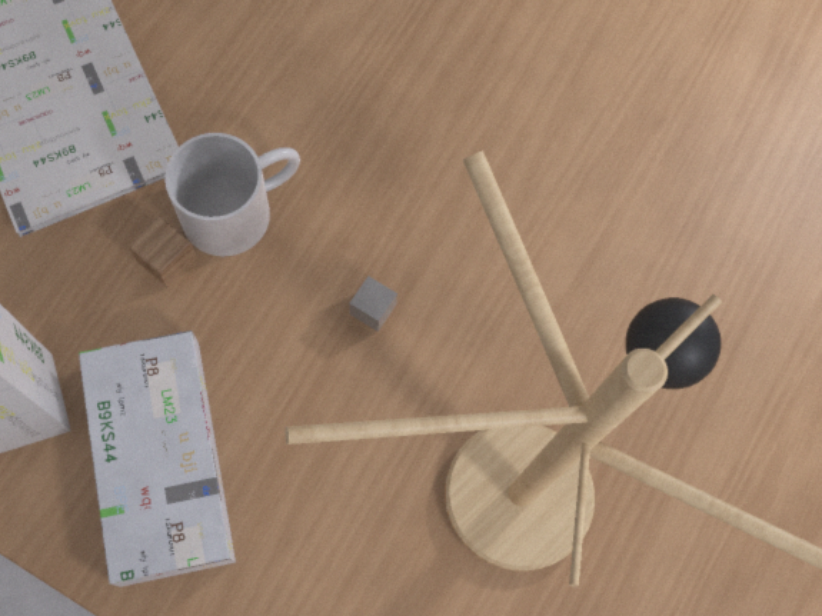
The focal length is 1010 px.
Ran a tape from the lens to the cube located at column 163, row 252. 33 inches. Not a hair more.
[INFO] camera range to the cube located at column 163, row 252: 33 inches
